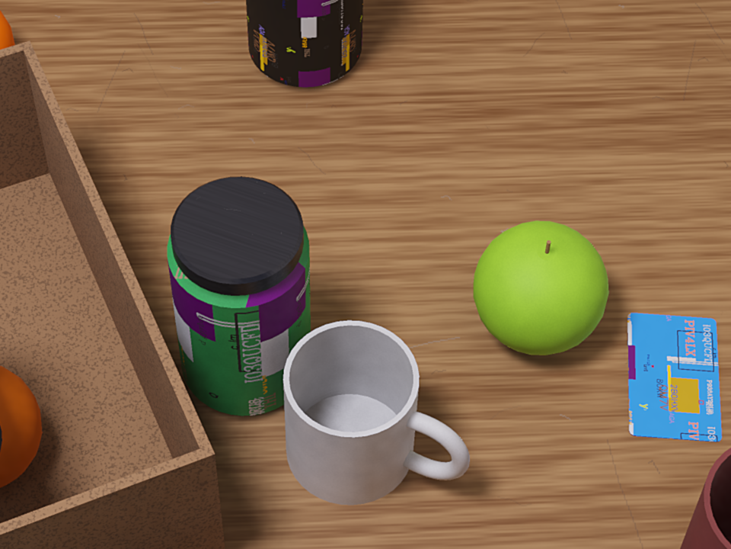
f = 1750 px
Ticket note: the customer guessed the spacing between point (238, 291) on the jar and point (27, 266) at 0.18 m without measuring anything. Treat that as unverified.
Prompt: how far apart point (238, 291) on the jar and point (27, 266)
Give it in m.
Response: 0.216

